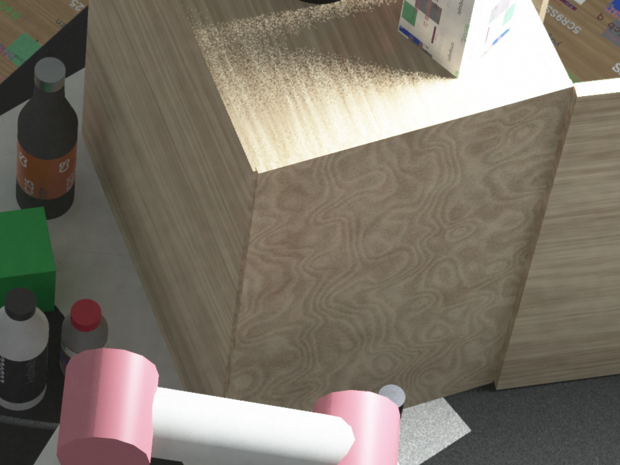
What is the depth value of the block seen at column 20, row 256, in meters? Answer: 3.42
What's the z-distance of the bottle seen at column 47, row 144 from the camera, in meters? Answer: 3.42
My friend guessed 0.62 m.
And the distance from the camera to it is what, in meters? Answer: 3.42
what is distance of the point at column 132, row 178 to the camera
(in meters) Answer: 3.41
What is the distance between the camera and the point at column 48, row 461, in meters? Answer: 2.85
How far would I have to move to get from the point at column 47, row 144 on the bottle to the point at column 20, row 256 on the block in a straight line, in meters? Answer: 0.11
